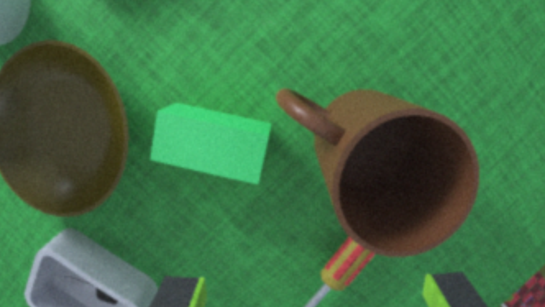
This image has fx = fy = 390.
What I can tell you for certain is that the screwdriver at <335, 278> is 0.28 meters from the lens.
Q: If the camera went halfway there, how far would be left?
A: 0.14 meters
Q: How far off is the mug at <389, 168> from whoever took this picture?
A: 0.279 meters
